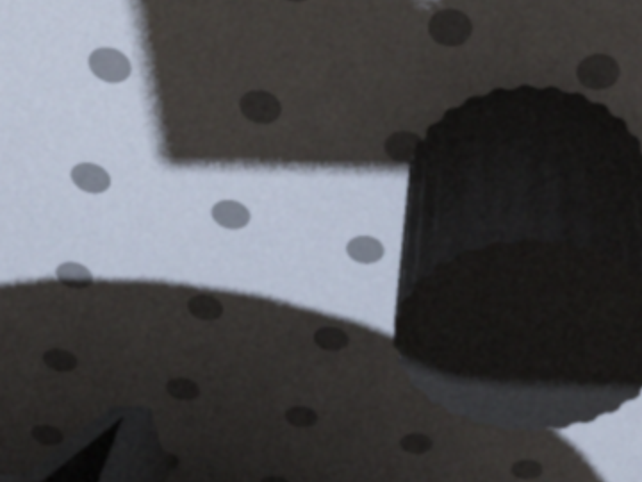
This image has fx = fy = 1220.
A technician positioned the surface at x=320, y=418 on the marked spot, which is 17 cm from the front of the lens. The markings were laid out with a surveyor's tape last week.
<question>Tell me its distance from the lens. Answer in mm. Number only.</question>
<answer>170</answer>
